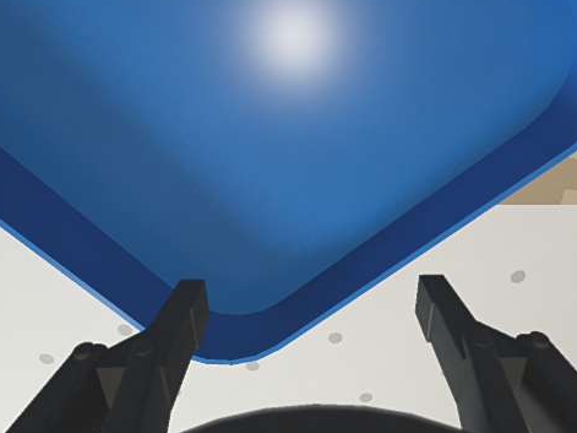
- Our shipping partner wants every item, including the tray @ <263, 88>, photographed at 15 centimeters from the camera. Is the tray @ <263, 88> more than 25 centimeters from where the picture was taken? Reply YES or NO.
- NO
